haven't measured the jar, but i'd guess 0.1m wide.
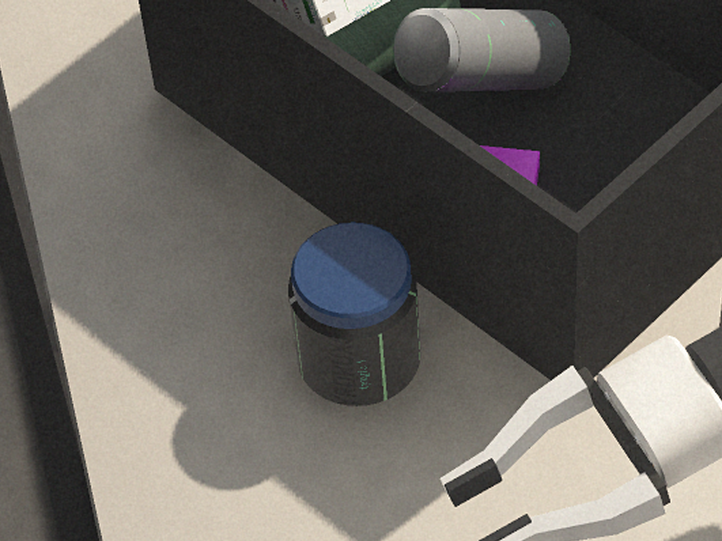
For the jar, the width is 0.08m.
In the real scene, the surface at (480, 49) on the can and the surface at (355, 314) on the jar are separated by 0.22m, point to point.
